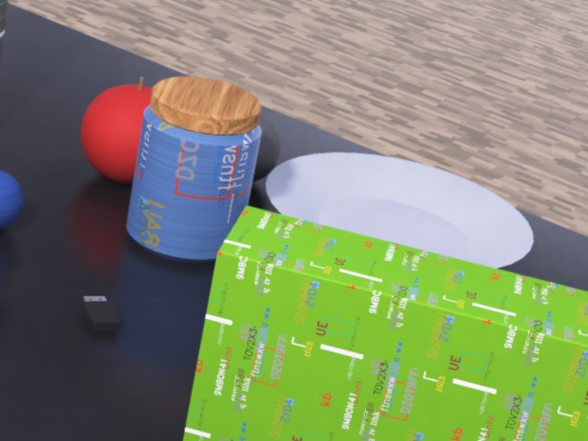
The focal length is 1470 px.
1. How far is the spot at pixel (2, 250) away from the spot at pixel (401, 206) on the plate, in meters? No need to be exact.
Roughly 0.35 metres
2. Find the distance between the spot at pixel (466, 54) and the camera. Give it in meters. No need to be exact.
Roughly 4 metres
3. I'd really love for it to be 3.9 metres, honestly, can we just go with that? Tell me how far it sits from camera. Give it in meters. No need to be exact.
Roughly 4 metres
